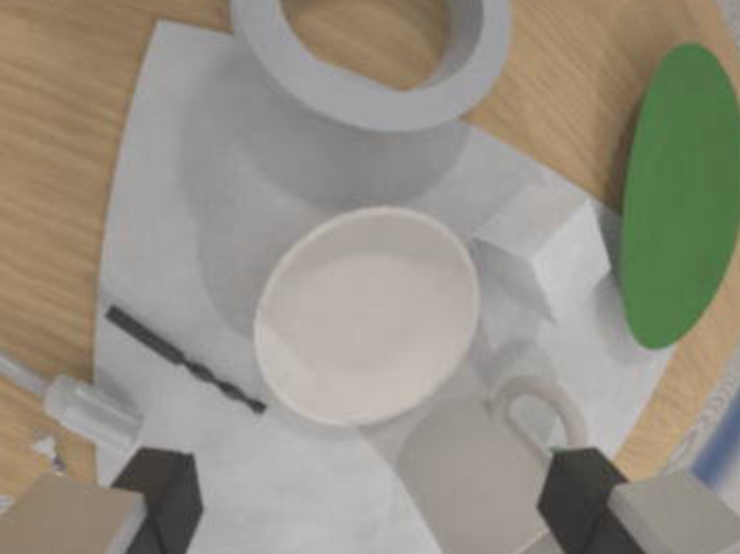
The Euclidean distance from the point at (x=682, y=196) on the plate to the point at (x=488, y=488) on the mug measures 254 mm.
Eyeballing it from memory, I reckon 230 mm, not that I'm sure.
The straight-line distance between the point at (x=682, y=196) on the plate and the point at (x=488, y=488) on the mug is 254 mm.
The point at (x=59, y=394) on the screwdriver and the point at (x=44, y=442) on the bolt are 39 mm apart.
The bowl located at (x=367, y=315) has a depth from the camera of 172 mm.
